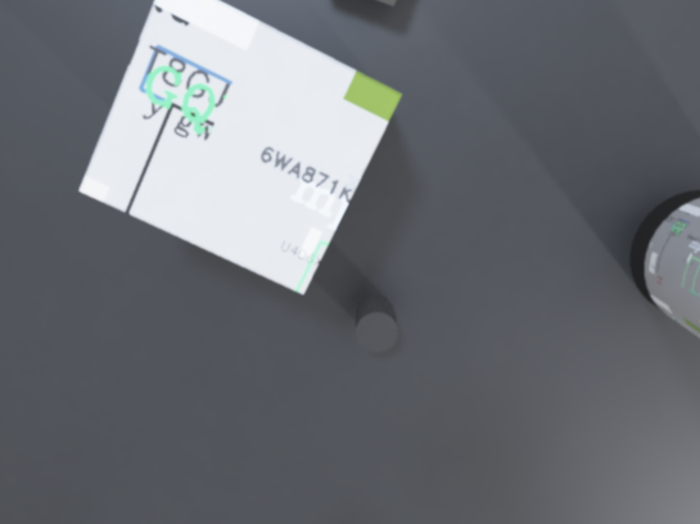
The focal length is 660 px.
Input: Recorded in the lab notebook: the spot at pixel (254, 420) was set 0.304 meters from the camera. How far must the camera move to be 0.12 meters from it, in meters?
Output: 0.184
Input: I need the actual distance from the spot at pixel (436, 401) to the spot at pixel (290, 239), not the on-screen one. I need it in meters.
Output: 0.142
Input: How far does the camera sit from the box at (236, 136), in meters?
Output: 0.184
